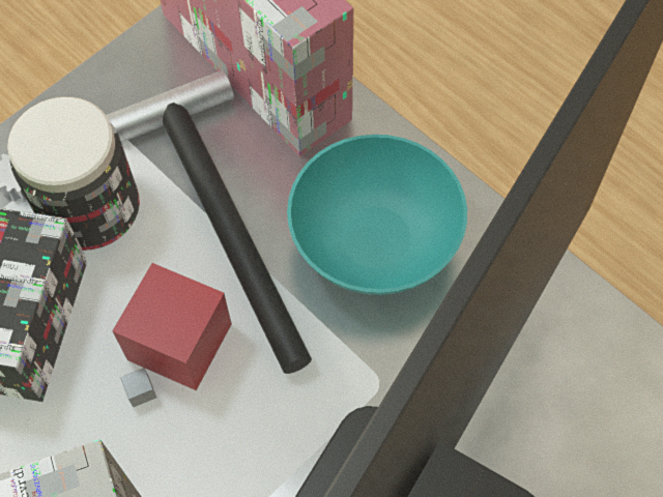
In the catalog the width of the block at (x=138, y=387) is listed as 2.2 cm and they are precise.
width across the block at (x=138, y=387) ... 2.2 cm
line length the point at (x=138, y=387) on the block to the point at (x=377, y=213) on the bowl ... 27.8 cm
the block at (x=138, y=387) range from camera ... 91 cm
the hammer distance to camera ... 98.4 cm
